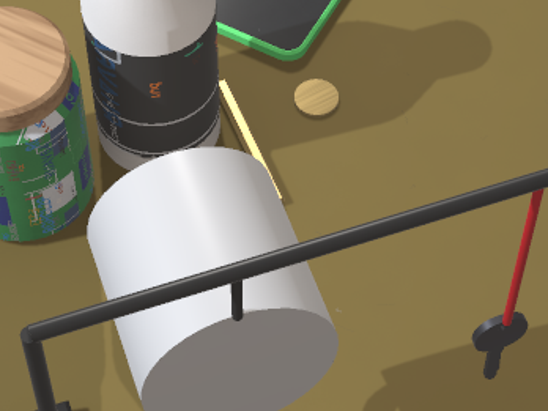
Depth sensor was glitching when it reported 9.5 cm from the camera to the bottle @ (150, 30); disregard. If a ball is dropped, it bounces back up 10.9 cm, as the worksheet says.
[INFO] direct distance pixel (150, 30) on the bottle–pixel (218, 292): 19.5 cm
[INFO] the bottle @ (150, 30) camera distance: 74.9 cm
